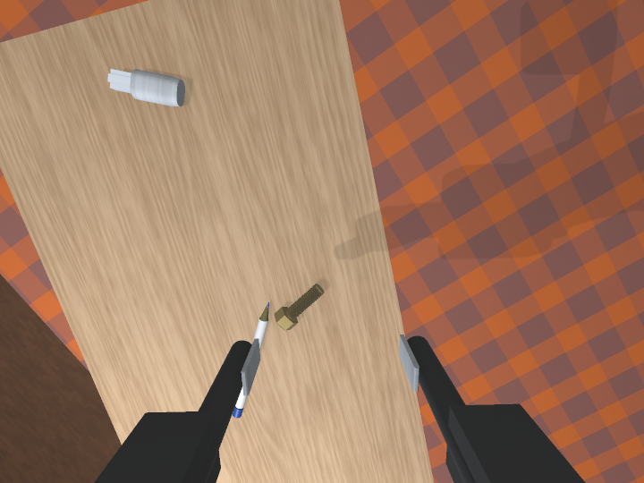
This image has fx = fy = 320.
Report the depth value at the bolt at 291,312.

23.7 cm.

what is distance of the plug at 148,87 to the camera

20.3 cm.

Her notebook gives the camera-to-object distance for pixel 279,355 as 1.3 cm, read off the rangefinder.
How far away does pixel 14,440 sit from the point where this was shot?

100.9 cm.

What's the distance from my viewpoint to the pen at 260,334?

24.6 cm.

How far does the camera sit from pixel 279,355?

It looks closer to 25.7 cm, so I'd double-check that 1.3 cm.

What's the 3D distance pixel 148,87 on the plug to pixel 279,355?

21.4 cm.

